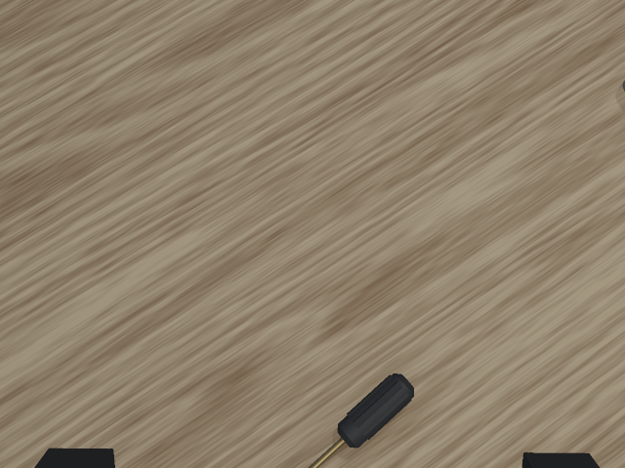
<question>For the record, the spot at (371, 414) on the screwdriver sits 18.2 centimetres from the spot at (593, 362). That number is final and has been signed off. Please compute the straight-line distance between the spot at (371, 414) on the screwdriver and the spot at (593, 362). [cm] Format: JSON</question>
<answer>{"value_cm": 18.2}</answer>
